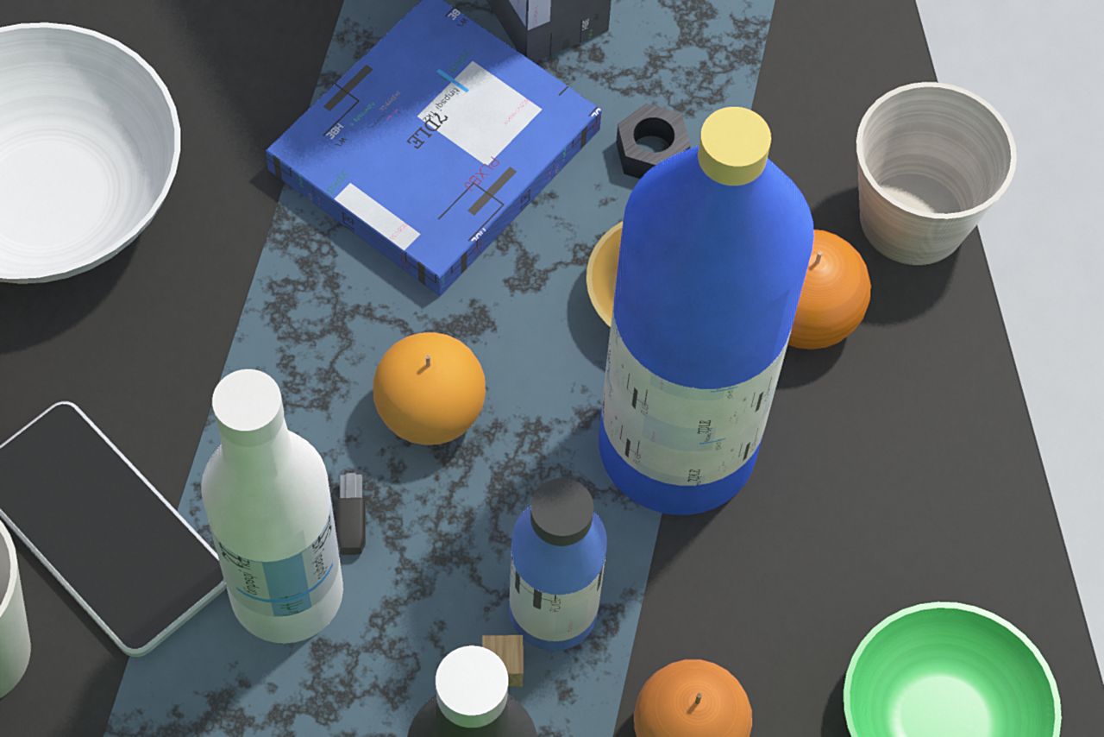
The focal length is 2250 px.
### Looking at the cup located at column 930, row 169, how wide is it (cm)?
8.7

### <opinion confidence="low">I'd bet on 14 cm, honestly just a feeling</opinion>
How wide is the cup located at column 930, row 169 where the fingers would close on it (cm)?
8.7

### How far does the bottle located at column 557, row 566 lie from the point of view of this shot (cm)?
109

